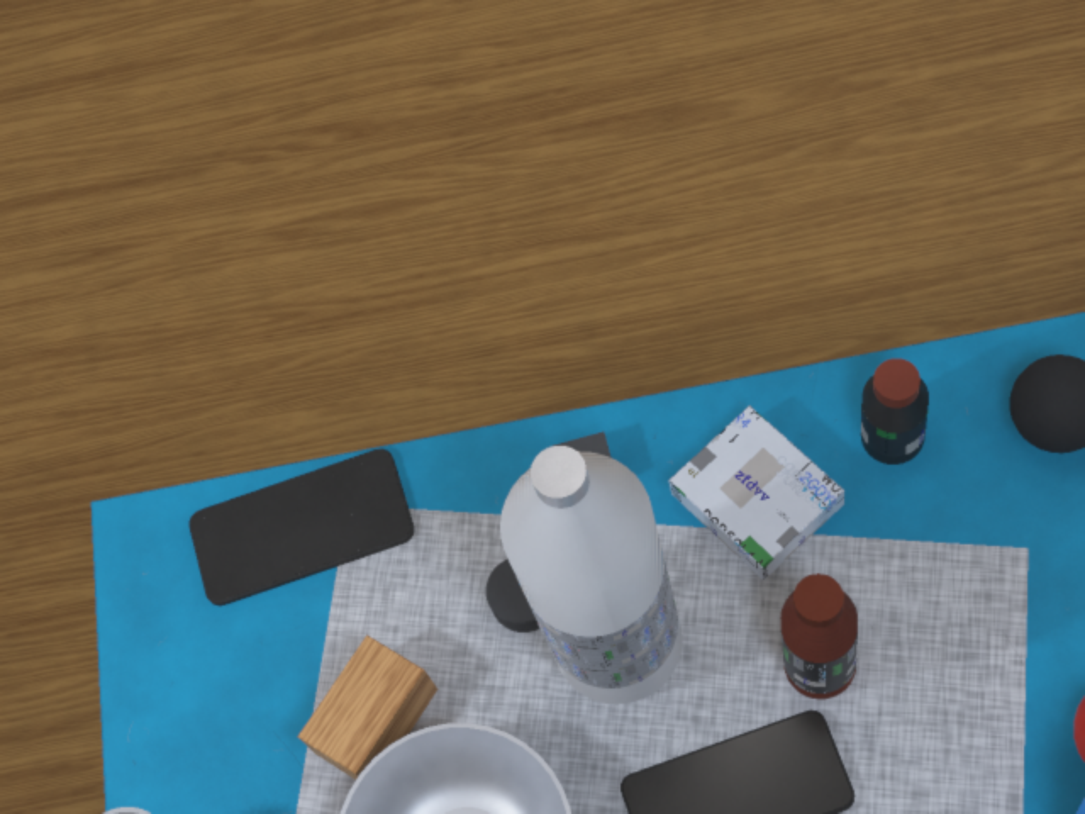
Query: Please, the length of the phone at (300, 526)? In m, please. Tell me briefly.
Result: Around 0.15 m long.
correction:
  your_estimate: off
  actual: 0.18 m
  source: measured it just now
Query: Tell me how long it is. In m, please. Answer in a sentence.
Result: It's 0.18 m long.
